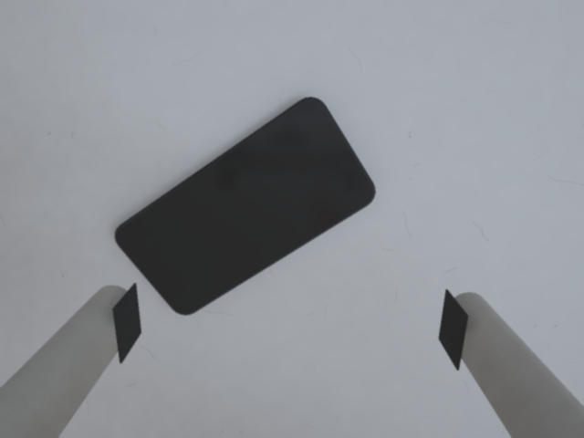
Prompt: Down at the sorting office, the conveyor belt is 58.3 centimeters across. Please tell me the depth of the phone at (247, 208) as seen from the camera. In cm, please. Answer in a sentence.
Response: Relative to the camera, the phone at (247, 208) sits at a depth of 24.7 centimeters.

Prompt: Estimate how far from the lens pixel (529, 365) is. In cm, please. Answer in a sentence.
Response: The z-distance from the camera to pixel (529, 365) is 9.9 centimeters.

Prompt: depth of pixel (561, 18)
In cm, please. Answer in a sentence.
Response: The camera depth at pixel (561, 18) is 22.3 centimeters.

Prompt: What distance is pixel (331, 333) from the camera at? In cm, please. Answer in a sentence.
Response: Measured from the camera, pixel (331, 333) is 28.3 centimeters away.

